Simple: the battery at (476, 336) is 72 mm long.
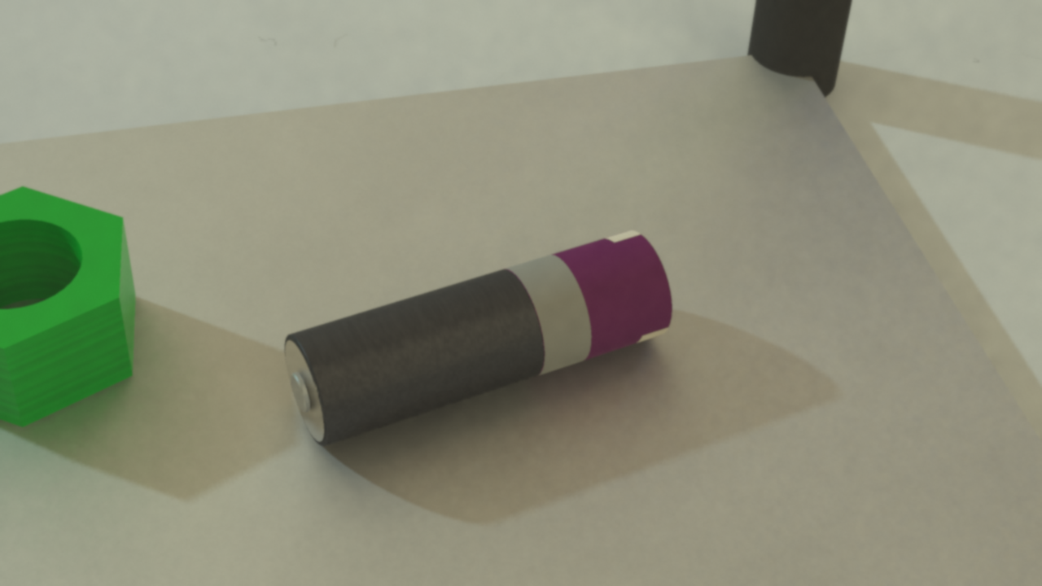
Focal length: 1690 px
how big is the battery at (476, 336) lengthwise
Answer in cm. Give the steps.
Real size ≈ 7.2 cm, as given
So the length is 7.2 cm.
